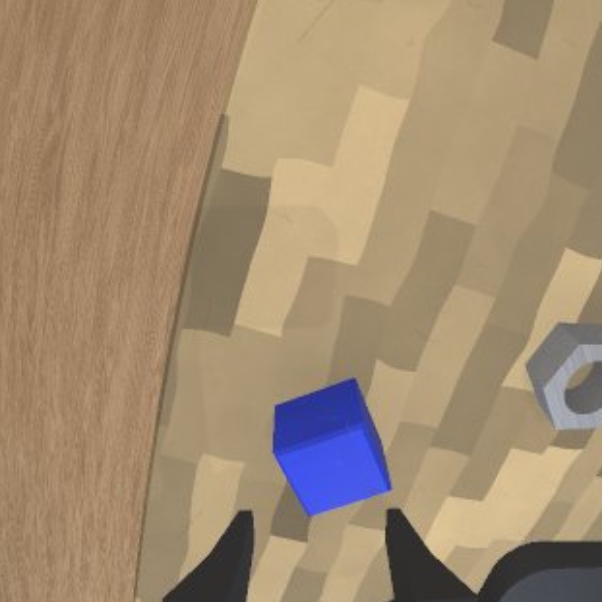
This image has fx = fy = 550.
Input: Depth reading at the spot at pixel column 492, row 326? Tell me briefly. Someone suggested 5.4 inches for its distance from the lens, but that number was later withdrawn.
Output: Around 8.1 inches.
